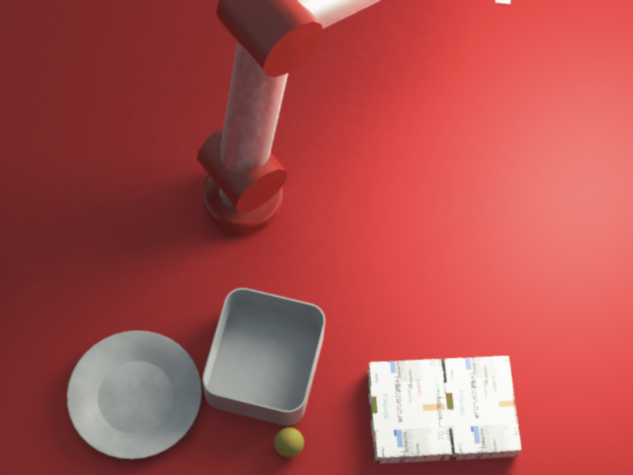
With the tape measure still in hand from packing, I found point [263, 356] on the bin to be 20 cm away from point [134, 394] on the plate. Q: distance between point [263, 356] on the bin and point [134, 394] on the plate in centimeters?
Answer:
20 cm.
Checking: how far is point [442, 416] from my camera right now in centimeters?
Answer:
177 cm.
